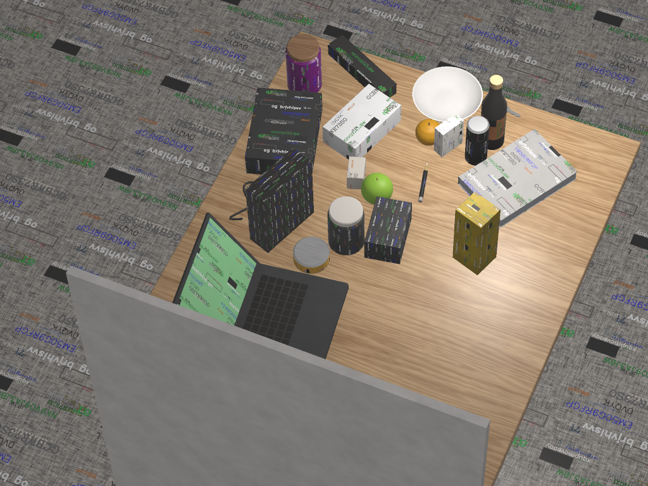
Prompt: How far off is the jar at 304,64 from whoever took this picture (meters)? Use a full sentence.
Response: The z-distance from the camera to the jar at 304,64 is 4.79 meters.

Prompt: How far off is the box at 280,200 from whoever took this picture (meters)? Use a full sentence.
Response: Along the camera's viewing axis, the box at 280,200 is 4.54 meters out.

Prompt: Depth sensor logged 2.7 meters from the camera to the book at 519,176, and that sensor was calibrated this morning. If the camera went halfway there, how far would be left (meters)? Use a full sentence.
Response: Going by the figure you gave, it's 1.35 meters.

